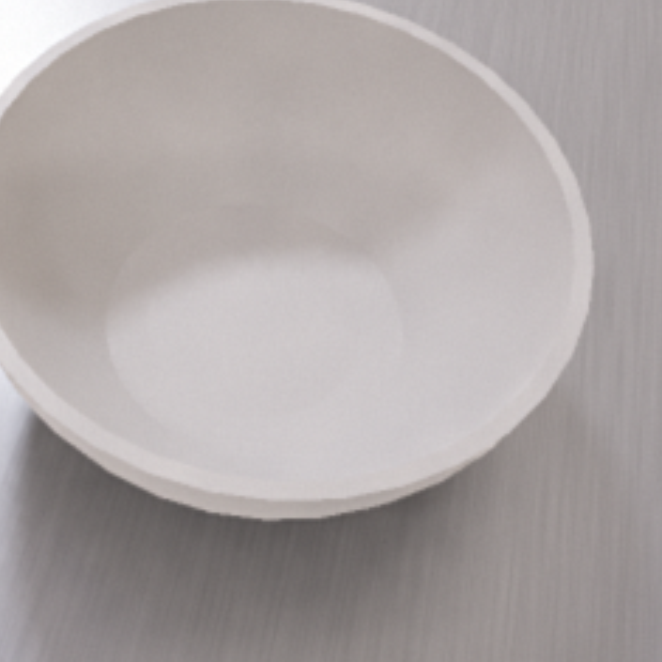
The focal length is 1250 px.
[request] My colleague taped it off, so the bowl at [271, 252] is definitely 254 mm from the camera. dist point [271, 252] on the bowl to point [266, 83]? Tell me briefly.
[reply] I get 35 mm.
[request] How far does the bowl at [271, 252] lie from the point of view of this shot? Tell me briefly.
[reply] The camera is 254 mm from the bowl at [271, 252].
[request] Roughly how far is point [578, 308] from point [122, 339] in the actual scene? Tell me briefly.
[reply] Straight line: 85 mm.
